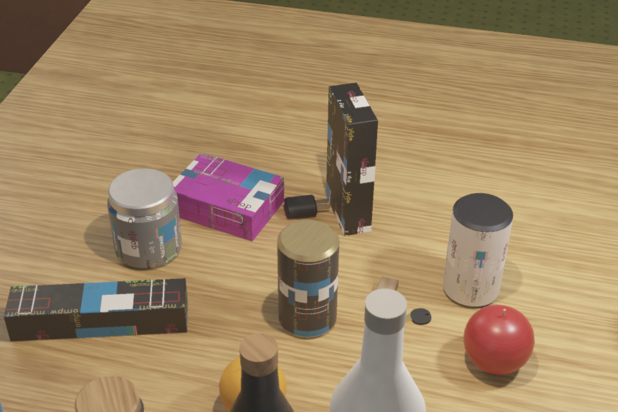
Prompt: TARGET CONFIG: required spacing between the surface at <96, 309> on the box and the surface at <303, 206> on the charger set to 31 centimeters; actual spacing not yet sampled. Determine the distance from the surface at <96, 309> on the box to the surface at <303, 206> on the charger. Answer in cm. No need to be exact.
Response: around 30 centimeters

